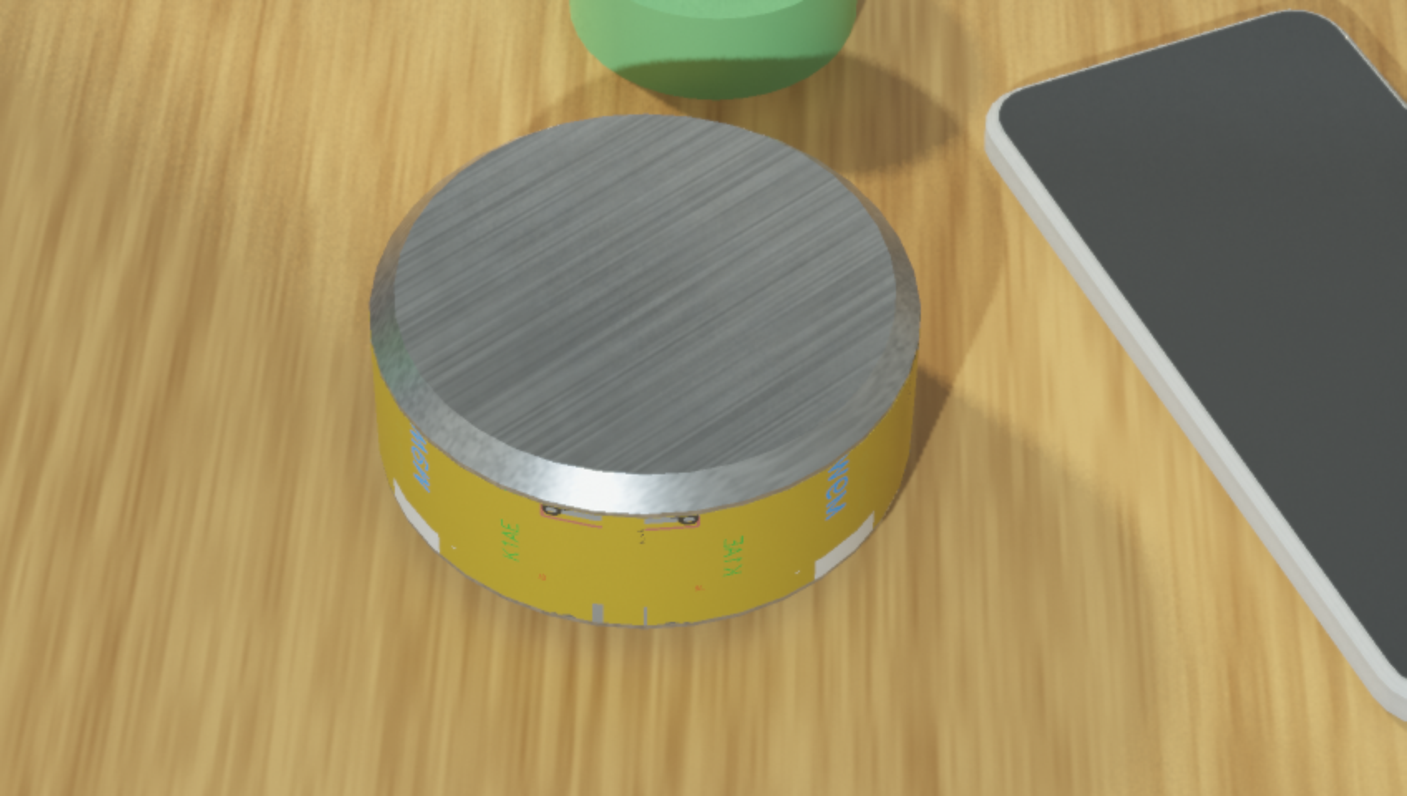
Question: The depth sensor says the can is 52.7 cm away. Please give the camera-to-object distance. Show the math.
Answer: Distance from the camera = 52.7 cm (from the question)
There's nothing to calculate: the depth is 52.7 cm.
